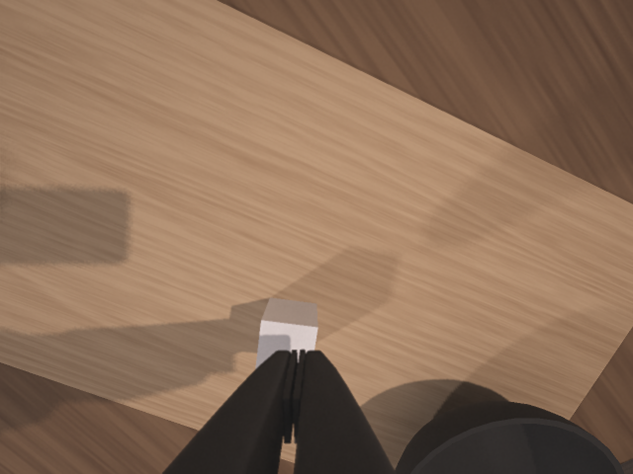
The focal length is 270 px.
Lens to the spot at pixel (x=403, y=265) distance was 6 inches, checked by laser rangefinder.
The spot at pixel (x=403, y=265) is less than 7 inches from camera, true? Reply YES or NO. YES
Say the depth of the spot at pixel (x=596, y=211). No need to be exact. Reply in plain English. That's 6 inches.
